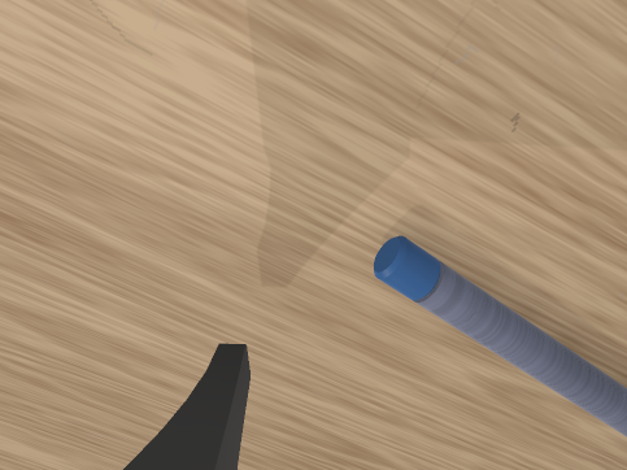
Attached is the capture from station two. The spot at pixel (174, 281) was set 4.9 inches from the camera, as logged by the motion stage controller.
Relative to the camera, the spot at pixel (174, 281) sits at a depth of 4.9 inches.
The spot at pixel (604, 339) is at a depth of 4.9 inches.
